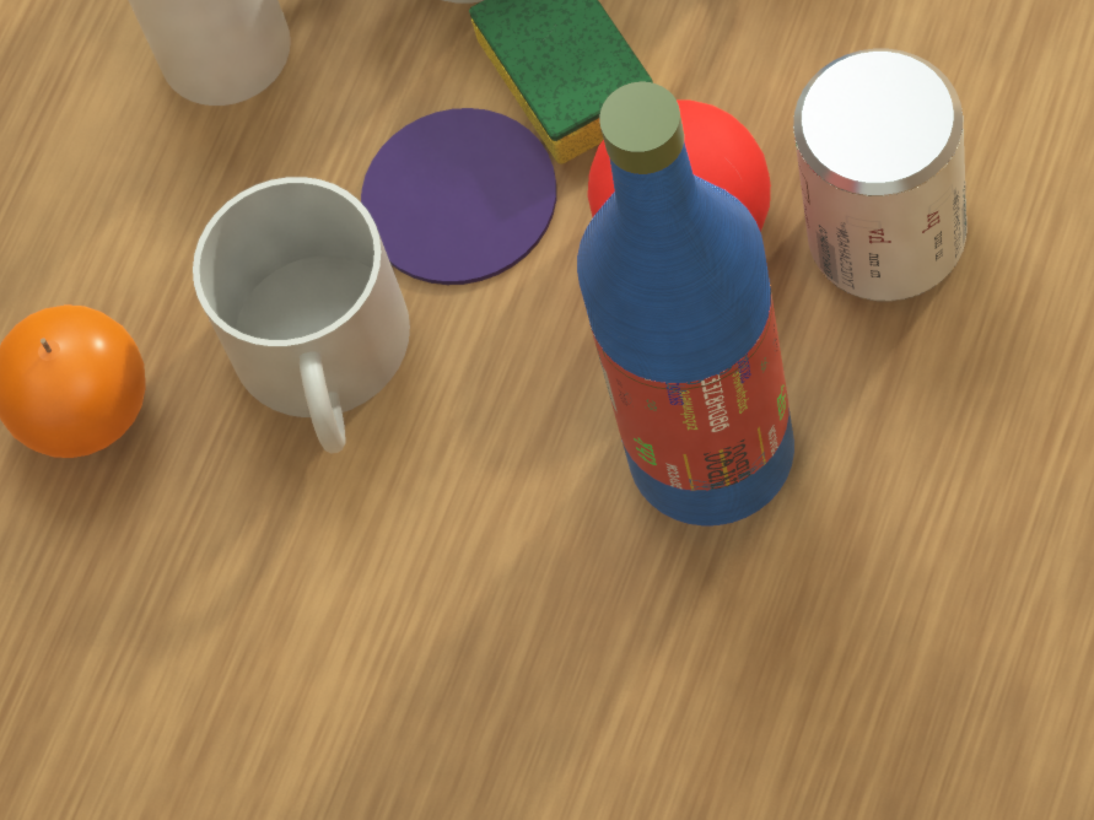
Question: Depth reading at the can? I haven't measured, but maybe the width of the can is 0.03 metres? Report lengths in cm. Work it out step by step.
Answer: Physical size ≈ 7.2 cm
Edges: (800, 177), (964, 171)
Size in pixels = √((964 − 800)² + (177 − 171)²) = 164 px
Focal length ≈ 3200 px
Distance from the camera = focal length × physical size ÷ size in pixels = 3200 × 7.2 ÷ 164 = 140.5 cm
